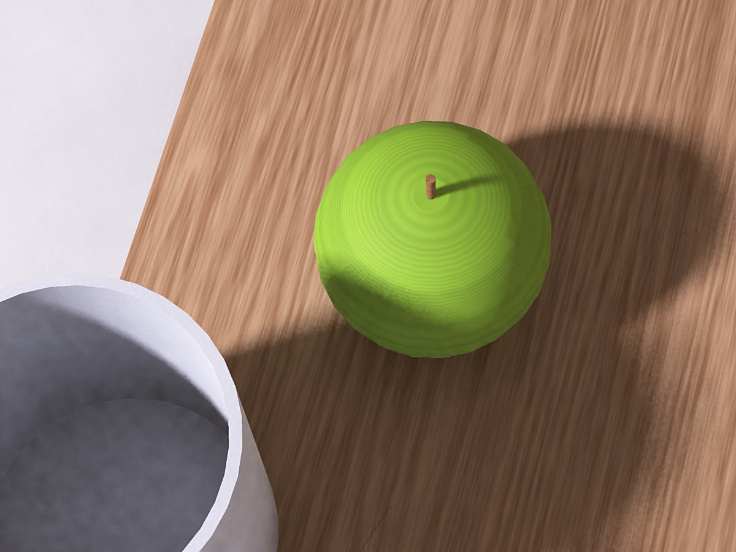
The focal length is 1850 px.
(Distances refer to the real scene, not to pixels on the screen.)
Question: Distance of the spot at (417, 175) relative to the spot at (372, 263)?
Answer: 2.5 centimetres

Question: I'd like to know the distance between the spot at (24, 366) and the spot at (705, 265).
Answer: 19.2 centimetres

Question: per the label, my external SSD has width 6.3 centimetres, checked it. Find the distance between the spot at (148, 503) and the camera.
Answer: 50 centimetres

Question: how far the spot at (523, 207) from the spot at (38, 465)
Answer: 15 centimetres

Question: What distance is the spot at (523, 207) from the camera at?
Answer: 47.7 centimetres

